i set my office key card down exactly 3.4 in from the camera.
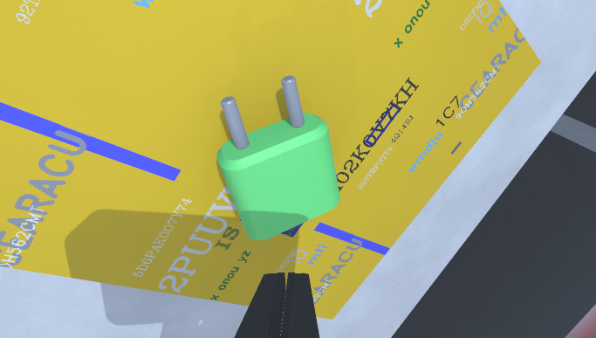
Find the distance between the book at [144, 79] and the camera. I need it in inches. 4.2 in
